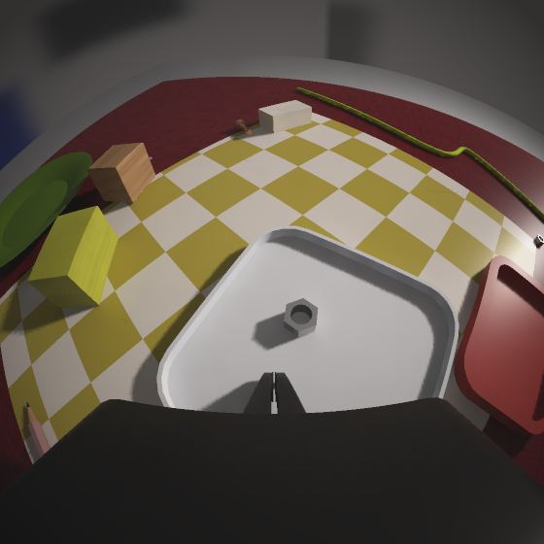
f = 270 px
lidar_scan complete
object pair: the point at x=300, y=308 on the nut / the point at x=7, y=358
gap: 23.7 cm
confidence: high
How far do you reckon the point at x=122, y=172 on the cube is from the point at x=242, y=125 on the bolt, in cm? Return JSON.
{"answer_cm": 14.7}
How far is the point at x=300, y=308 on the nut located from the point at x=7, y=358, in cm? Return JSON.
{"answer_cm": 23.7}
